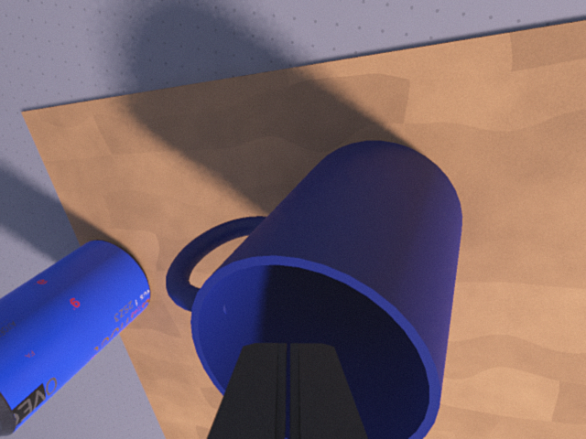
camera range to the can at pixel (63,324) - 10.2 inches
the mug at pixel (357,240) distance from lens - 5.2 inches
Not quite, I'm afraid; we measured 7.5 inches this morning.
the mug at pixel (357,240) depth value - 7.5 inches
